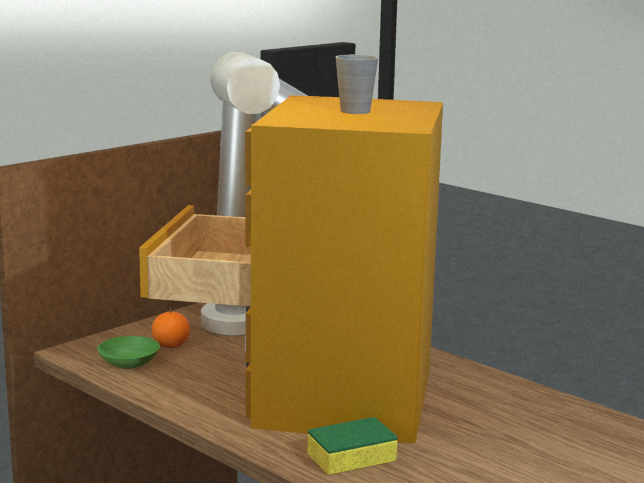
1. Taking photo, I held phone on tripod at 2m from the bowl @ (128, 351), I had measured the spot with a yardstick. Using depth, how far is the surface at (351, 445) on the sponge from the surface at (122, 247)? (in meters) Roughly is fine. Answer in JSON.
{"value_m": 0.8}
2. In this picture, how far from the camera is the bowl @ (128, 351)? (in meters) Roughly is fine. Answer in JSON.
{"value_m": 2}
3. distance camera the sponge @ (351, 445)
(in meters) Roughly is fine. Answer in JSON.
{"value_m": 1.6}
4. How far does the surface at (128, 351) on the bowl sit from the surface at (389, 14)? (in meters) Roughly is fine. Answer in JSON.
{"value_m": 3.2}
